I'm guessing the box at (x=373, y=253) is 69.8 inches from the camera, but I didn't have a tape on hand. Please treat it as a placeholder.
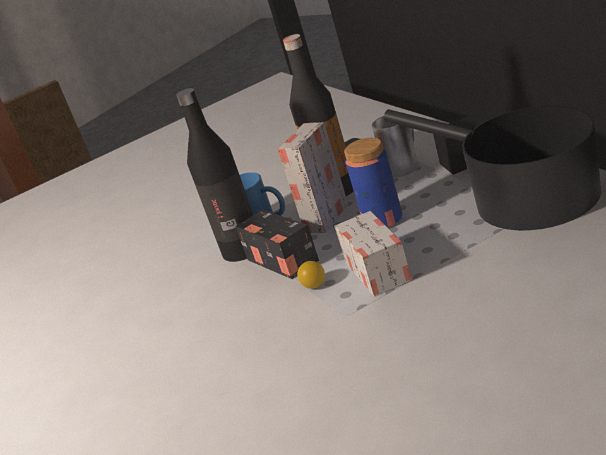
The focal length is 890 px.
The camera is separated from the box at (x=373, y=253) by 50.6 inches.
